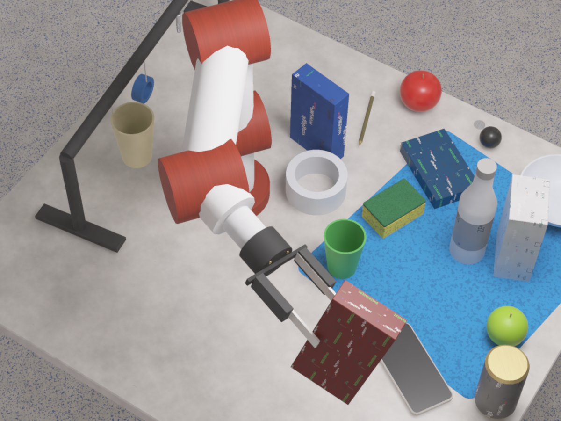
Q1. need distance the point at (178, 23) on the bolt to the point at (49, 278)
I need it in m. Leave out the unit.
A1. 0.49

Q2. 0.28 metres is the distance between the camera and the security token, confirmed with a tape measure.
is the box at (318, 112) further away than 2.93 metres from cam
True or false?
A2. false

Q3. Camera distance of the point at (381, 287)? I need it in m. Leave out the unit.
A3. 2.1

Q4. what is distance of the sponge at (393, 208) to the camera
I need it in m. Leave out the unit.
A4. 2.14

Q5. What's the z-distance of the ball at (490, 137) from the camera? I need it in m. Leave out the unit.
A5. 2.24

